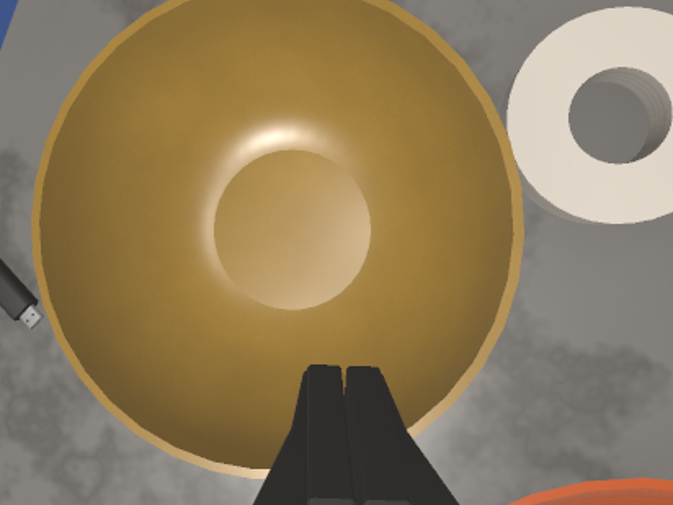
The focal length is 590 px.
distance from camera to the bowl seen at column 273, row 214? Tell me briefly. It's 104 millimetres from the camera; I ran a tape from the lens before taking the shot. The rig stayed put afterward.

Measured from the camera, the bowl seen at column 273, row 214 is 104 millimetres away.

